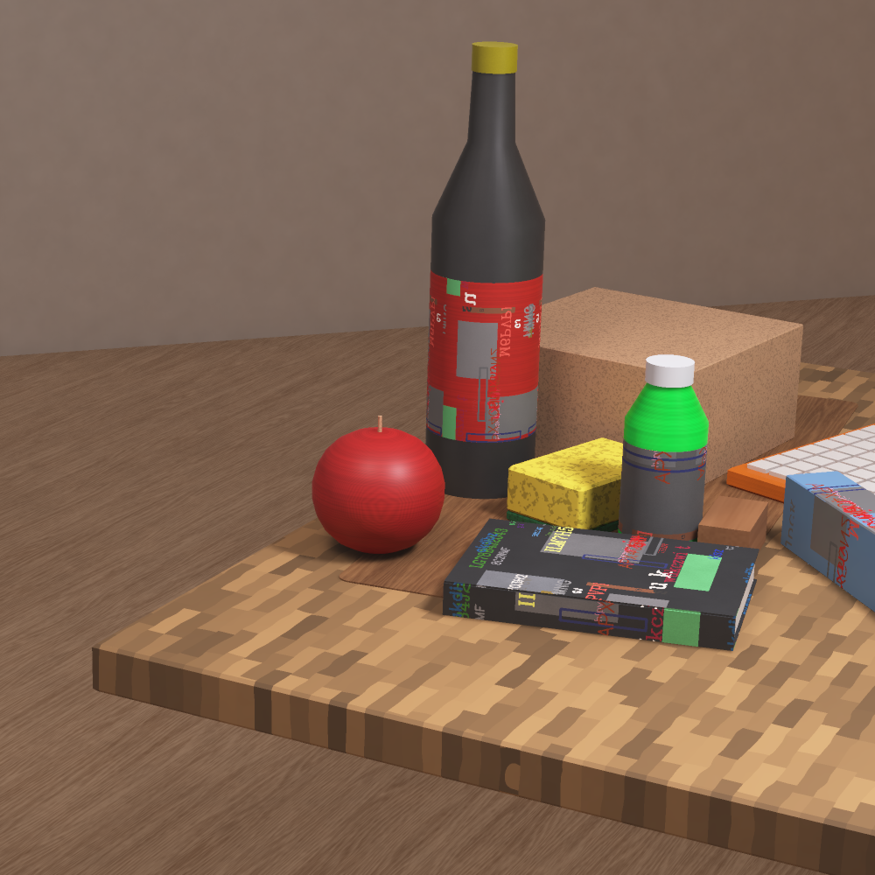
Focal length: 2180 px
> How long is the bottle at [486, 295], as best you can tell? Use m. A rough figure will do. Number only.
0.3
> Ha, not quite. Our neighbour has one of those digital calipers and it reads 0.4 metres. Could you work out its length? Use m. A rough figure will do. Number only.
0.4
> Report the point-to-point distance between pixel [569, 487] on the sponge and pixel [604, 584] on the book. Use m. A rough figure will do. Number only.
0.2
